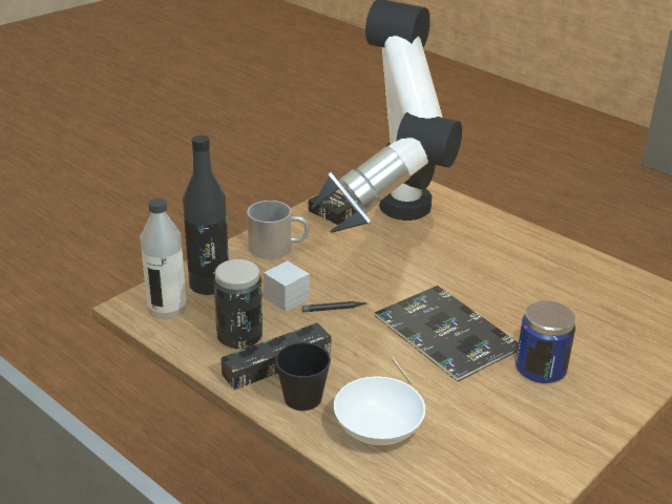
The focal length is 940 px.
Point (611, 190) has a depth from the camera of 11.1 ft.
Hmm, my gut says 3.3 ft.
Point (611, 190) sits 11.1 ft from the camera.
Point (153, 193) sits 10.8 ft from the camera.
